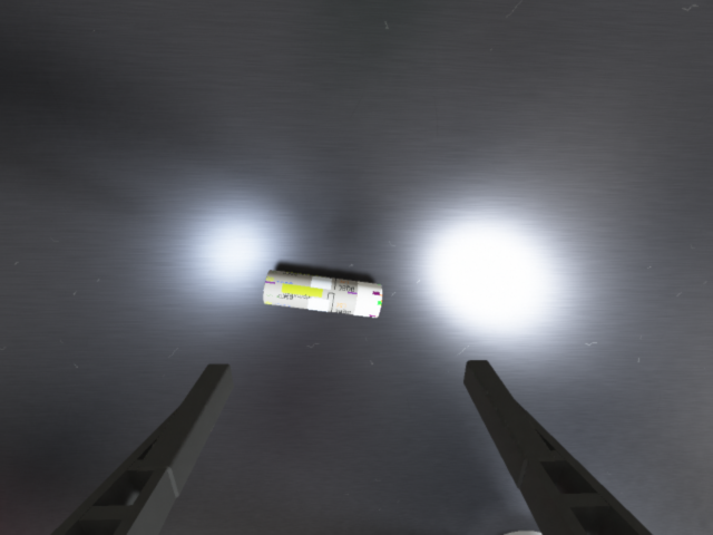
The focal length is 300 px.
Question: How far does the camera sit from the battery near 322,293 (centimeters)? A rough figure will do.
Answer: 18 cm.

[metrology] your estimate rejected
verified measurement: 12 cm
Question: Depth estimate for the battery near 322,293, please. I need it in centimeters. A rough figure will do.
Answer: 12 cm.

